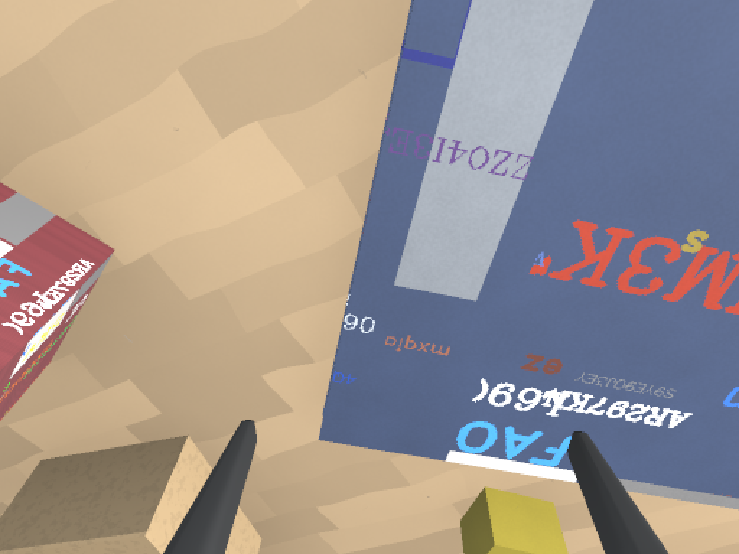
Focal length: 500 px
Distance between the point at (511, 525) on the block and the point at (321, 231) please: ~12.7 cm
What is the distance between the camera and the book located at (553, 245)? ~11.9 cm
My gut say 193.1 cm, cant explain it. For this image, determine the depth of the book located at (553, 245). ~11.9 cm
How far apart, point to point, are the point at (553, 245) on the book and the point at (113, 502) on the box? ~15.6 cm
